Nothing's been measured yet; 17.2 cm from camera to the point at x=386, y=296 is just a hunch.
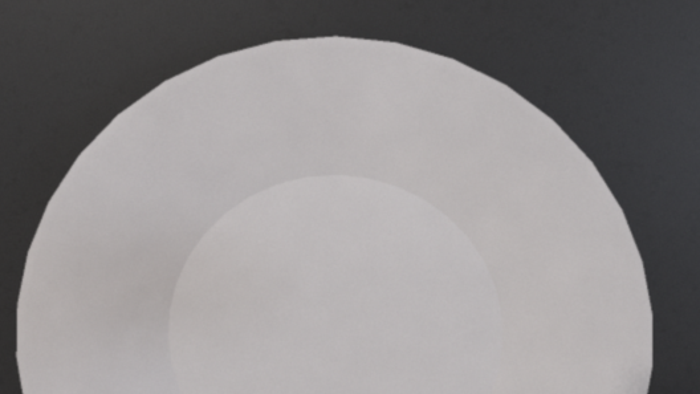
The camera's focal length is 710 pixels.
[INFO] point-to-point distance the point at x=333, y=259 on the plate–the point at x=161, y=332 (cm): 6
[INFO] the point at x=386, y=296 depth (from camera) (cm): 22.4
